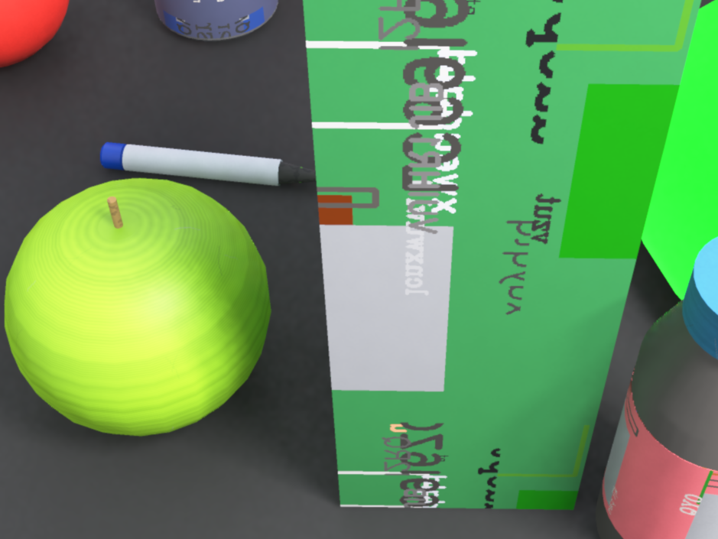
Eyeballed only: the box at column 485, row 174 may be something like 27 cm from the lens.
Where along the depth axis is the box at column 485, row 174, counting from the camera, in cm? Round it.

Measured from the camera, the box at column 485, row 174 is 22 cm away.

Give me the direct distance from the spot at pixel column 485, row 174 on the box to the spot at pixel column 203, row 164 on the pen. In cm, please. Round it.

Measured in 3D, the distance from the spot at pixel column 485, row 174 on the box to the spot at pixel column 203, row 164 on the pen is 21 cm.

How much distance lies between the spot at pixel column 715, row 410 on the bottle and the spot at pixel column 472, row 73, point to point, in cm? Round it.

Straight-line distance, the spot at pixel column 715, row 410 on the bottle to the spot at pixel column 472, row 73: 10 cm.

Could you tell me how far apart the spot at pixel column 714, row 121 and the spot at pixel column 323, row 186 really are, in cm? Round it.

Straight-line distance, the spot at pixel column 714, row 121 to the spot at pixel column 323, row 186: 24 cm.

